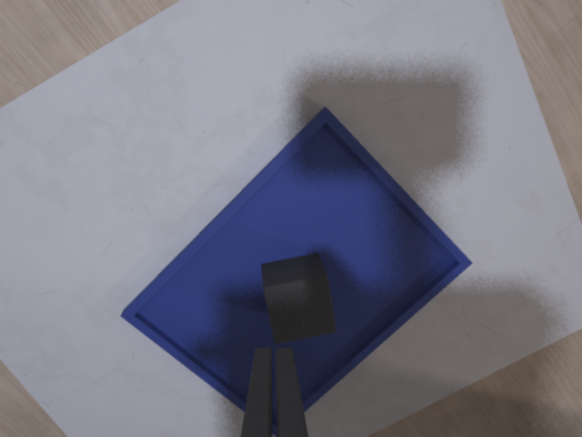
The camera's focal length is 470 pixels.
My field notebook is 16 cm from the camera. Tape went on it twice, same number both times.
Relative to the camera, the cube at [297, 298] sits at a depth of 30.2 cm.
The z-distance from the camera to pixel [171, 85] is 30.1 cm.
